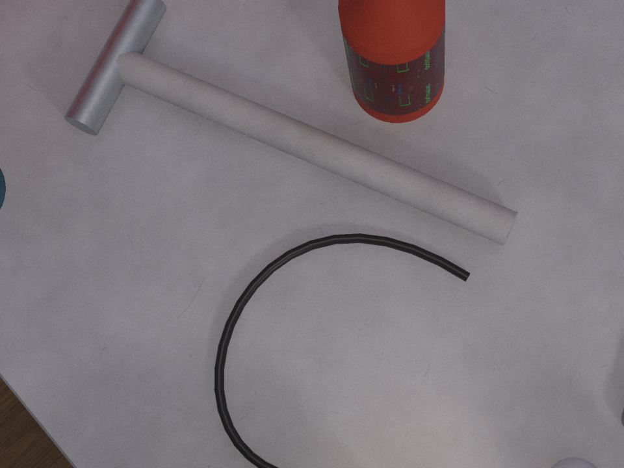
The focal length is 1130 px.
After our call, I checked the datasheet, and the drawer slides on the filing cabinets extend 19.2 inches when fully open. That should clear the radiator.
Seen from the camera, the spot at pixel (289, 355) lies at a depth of 30.4 inches.
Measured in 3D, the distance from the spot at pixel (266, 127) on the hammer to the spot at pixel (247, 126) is 0.6 inches.
